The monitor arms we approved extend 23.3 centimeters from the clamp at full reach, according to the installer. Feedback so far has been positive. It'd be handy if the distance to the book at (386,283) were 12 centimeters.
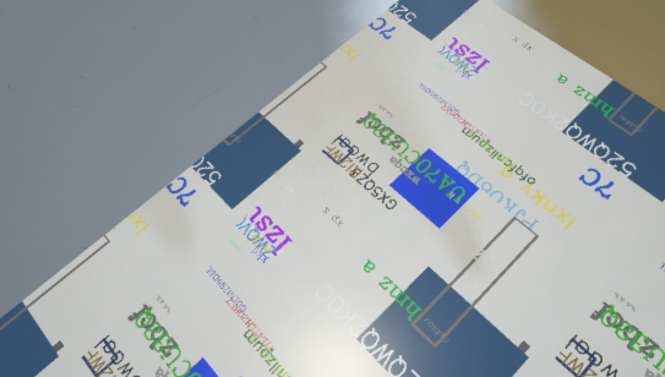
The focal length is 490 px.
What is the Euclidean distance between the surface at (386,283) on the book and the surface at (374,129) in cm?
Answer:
5.8
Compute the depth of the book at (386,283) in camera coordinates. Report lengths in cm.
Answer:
15.4
